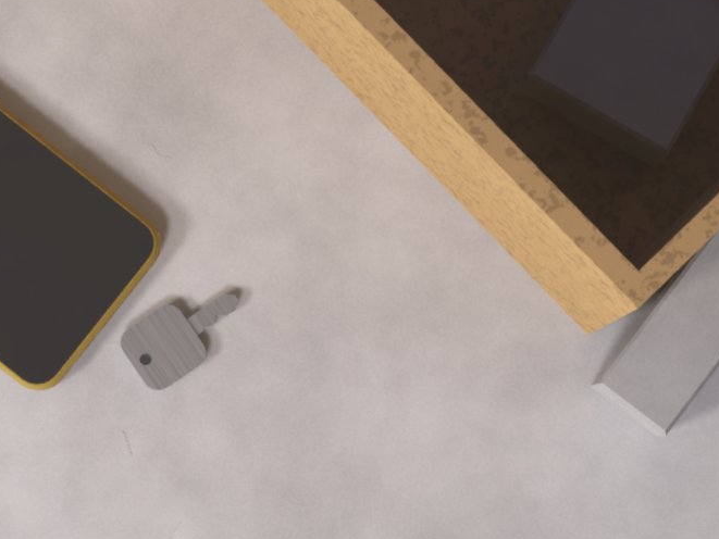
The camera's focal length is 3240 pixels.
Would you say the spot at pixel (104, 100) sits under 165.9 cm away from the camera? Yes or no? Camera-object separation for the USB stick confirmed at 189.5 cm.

Yes.

